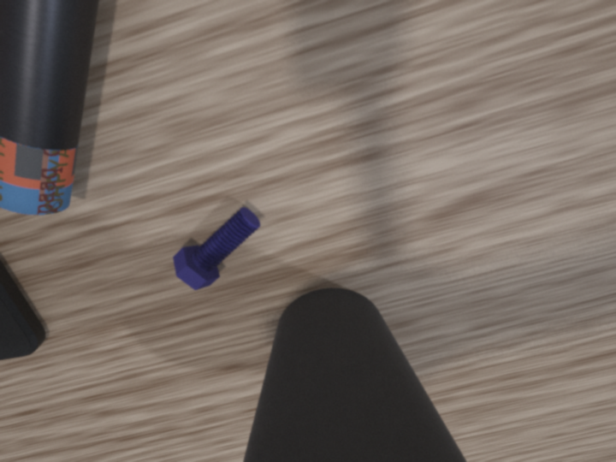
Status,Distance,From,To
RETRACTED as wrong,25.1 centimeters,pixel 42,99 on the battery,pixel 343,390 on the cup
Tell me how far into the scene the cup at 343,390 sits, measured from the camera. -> 9 centimeters
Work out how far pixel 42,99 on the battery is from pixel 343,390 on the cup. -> 11.3 centimeters
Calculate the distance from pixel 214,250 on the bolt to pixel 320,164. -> 4.9 centimeters
